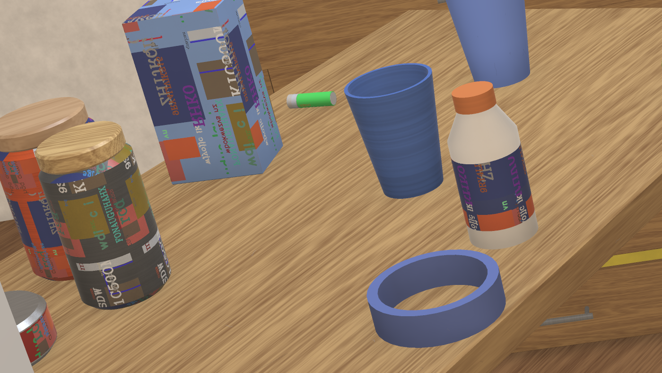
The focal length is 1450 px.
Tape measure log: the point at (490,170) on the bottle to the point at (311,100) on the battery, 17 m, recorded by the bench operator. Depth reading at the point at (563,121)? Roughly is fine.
49 inches.
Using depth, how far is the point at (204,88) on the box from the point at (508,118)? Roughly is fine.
14 inches.
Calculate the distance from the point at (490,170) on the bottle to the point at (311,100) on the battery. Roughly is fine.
It looks closer to 17 inches, so I'd double-check that 17 m.
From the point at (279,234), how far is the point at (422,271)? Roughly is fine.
8 inches.
